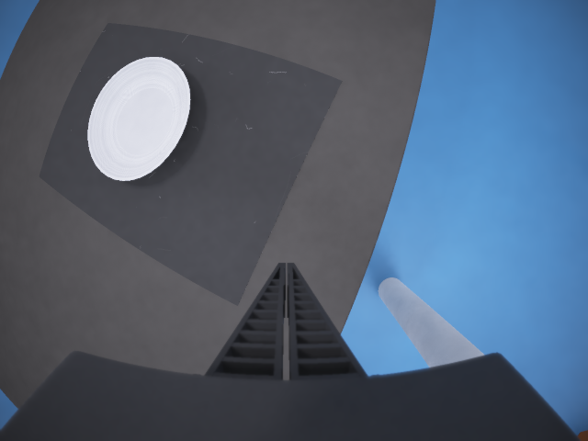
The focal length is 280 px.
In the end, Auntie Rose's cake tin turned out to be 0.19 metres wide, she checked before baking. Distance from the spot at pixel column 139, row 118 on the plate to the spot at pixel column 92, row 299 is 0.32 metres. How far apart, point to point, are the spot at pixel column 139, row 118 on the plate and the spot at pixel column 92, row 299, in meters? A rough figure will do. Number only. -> 0.32
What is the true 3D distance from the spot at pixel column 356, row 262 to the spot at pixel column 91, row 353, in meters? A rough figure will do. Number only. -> 0.51
